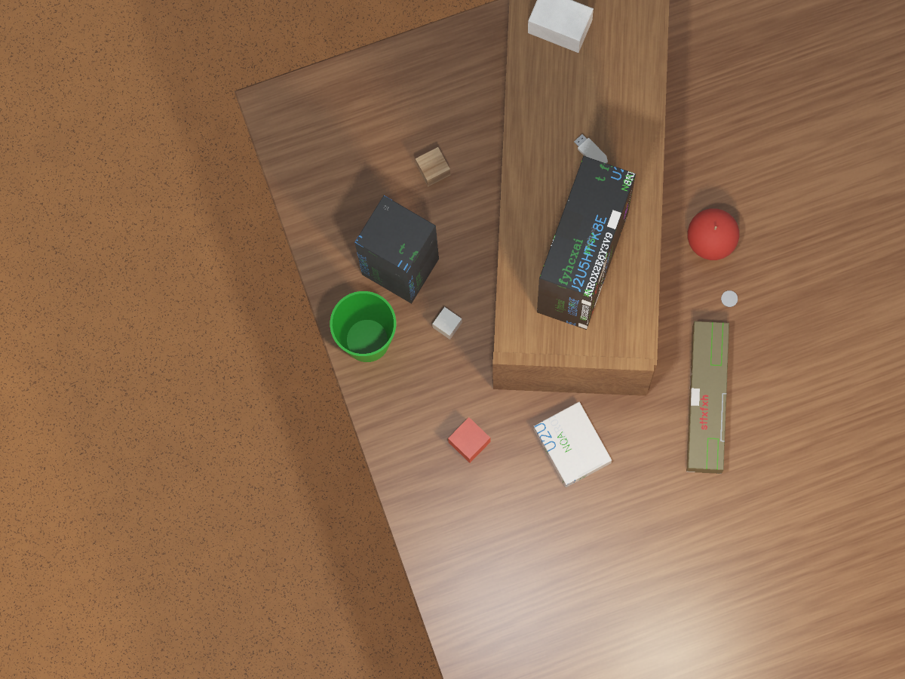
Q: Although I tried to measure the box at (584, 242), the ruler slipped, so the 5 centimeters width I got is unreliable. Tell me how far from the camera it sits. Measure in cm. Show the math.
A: Physical size: about 7.0 cm
Edge pixels: (556, 232), (613, 252)
Size in the image = sqrt((613 - 556)^2 + (252 - 232)^2) = 60 px
Focal length: about 2850 px
Depth = focal length * physical size / size in the image = 2850 * 7.0 / 60 = 332.5 cm
